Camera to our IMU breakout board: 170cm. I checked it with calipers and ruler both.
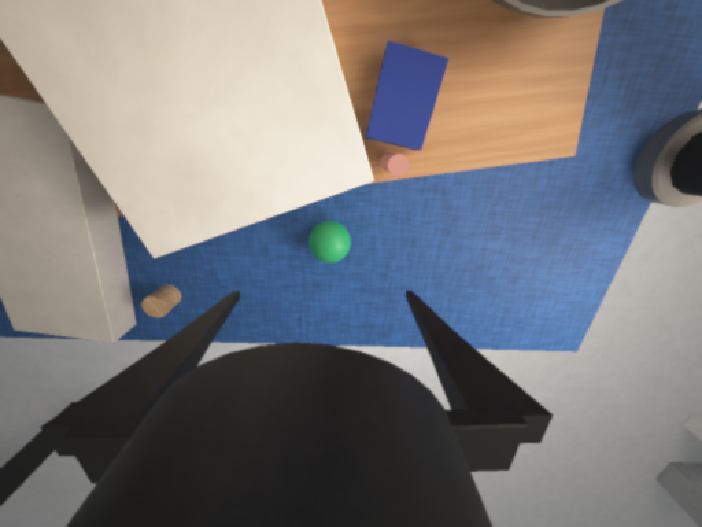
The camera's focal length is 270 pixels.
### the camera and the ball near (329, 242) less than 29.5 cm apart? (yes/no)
Yes

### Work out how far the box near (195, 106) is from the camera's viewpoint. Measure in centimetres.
16.9

